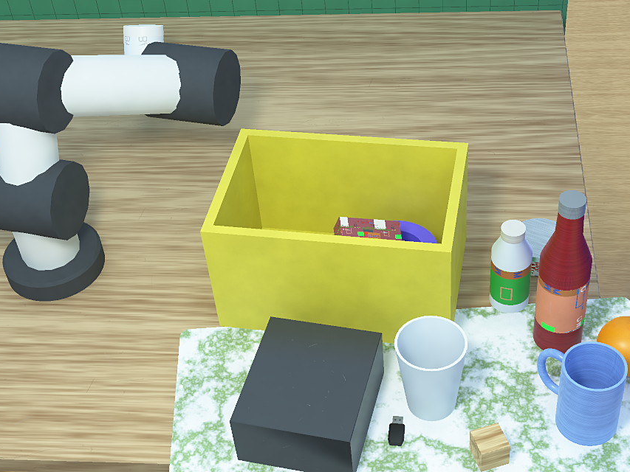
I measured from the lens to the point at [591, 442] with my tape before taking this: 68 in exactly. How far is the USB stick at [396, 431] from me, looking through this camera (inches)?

Approximately 69.7 in

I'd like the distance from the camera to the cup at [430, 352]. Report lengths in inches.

Approximately 71 in

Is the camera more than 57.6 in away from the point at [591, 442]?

Yes

